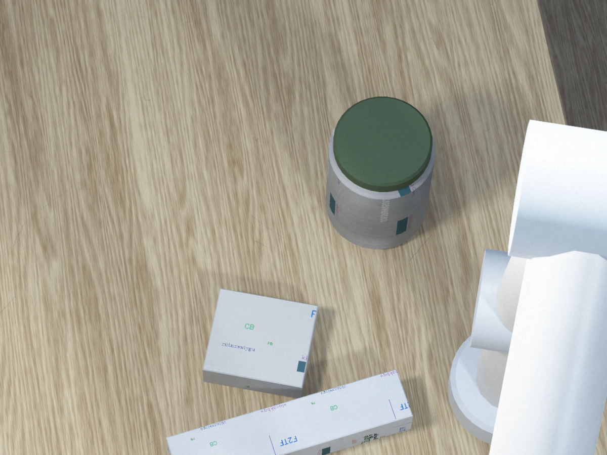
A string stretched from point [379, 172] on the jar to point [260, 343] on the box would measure 0.6 feet.
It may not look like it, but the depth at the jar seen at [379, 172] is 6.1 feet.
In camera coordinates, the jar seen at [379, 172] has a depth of 6.1 feet.
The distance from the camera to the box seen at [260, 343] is 6.3 feet.
